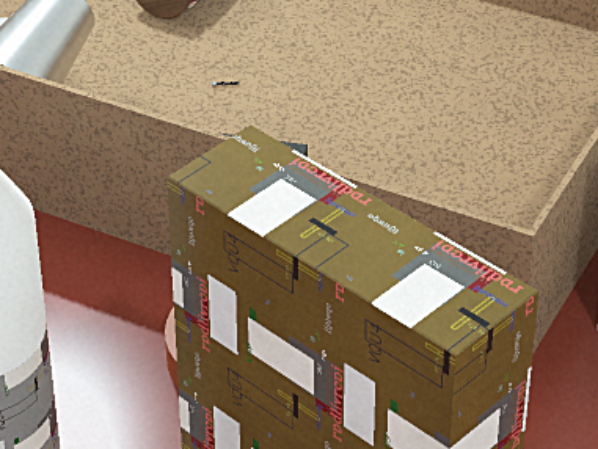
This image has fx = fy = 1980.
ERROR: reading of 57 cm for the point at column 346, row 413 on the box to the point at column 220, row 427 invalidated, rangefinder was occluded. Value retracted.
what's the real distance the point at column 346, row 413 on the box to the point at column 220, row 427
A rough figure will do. approximately 12 cm
